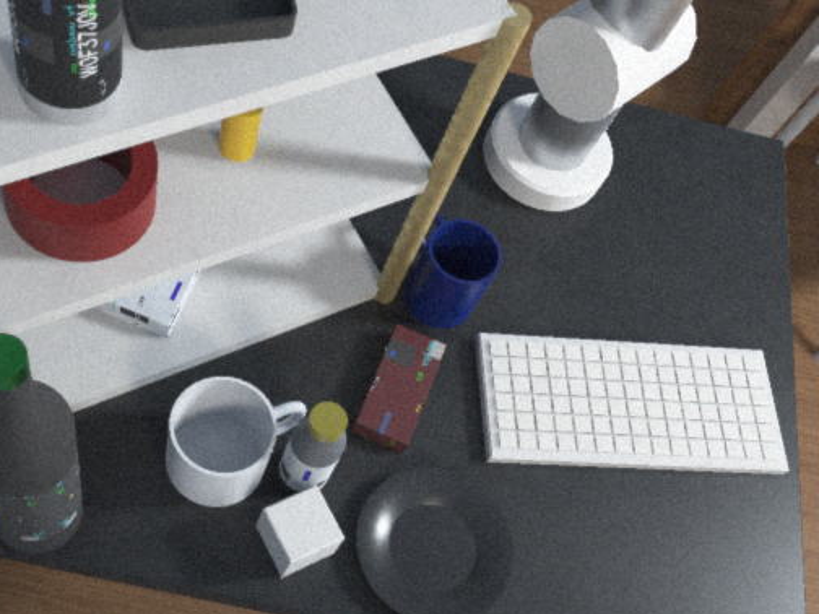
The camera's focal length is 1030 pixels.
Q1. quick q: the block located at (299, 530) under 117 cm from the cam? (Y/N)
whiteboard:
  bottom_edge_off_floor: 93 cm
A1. Y

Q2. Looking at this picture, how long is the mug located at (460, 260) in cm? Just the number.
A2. 11

